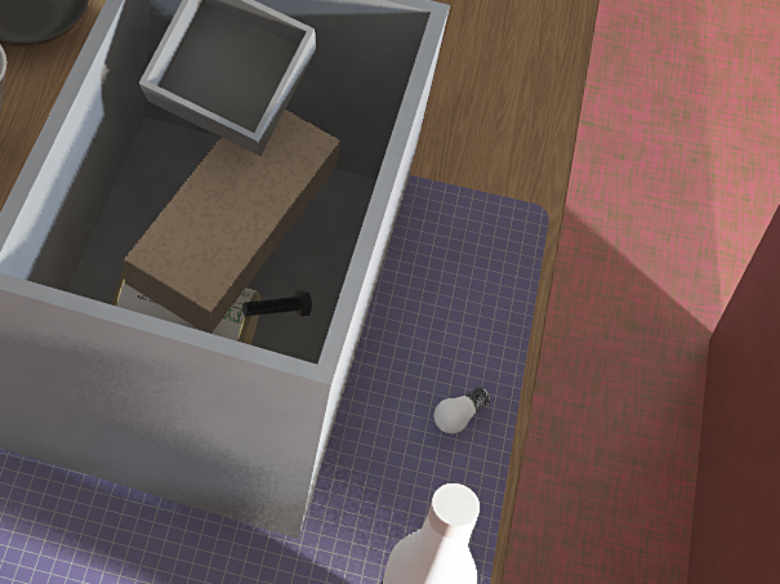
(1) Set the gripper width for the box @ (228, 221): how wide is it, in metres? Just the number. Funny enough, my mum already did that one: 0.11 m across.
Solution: 0.11
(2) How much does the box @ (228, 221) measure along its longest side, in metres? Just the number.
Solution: 0.24
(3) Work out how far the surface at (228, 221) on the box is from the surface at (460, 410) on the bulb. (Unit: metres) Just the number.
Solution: 0.3
